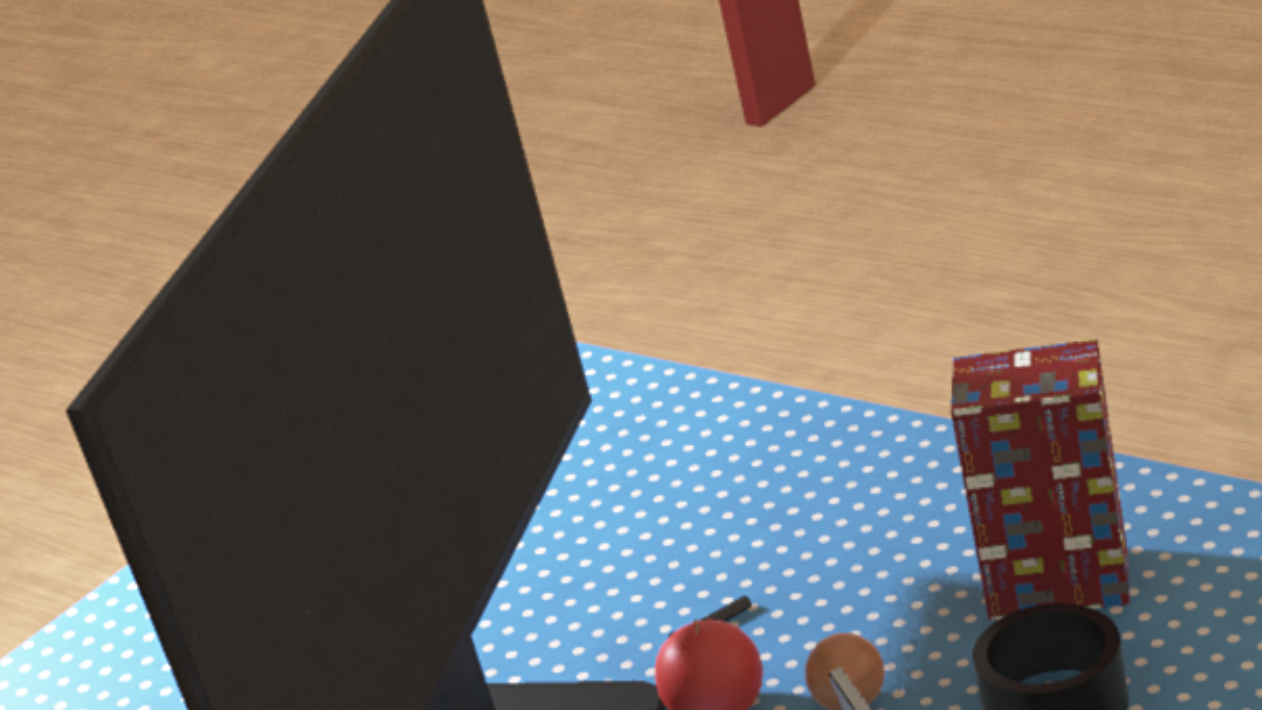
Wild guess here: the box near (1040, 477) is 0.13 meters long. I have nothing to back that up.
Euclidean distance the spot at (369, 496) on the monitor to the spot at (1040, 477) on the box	0.45 meters
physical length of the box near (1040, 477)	0.17 meters
